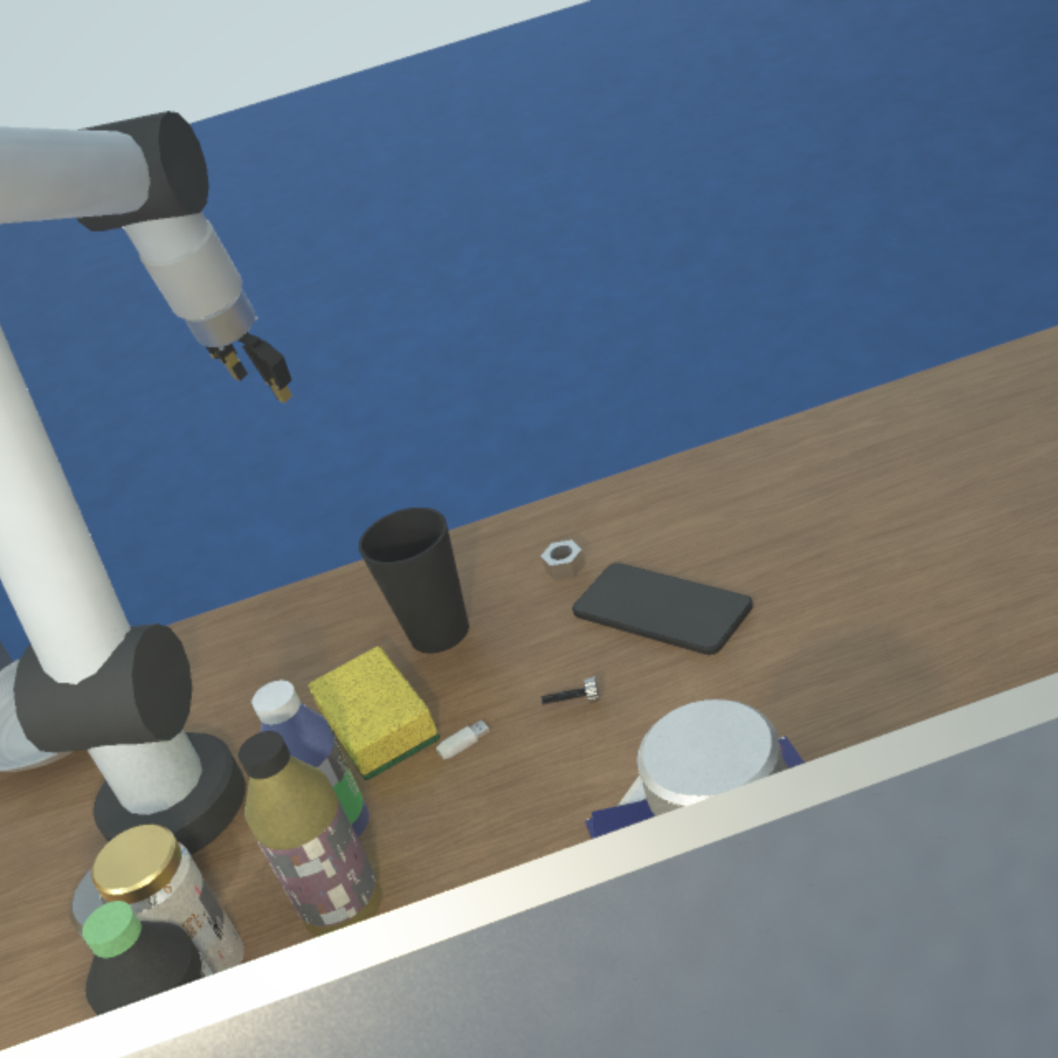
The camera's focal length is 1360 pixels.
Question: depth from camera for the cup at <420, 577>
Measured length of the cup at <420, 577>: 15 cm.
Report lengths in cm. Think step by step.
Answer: True span = 15.0 cm (your figure)
Edge pixels: (391, 513), (456, 643)
Span in pixels = sqrt((456 - 391)^2 + (643 - 513)^2) = 145 px
Distance from the camera = focal length * true span / span in pixels = 1360 * 15.0 / 145 = 140.7 cm
